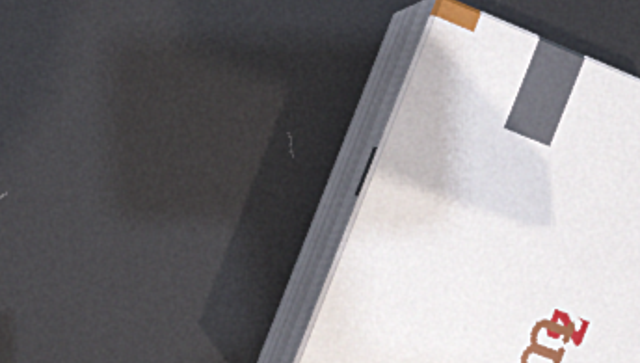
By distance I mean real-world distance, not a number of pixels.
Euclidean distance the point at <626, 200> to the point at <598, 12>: 4.5 centimeters
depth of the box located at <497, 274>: 12.6 centimeters
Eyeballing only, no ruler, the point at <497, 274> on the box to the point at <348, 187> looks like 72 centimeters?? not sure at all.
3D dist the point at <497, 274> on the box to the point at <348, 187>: 2.8 centimeters
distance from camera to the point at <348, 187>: 12.9 centimeters
